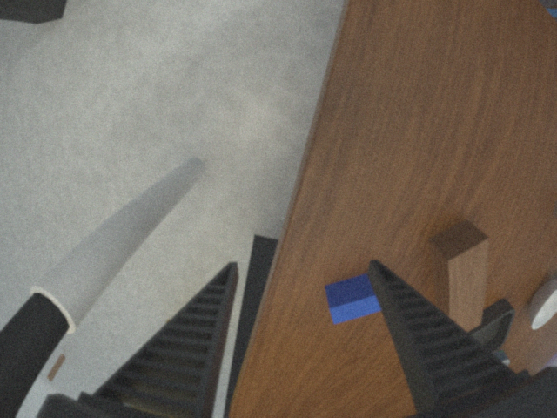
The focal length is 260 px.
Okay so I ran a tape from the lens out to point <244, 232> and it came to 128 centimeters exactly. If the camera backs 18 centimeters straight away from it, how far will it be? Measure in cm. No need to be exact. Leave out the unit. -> 146
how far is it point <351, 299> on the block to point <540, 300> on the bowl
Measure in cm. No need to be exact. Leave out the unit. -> 43
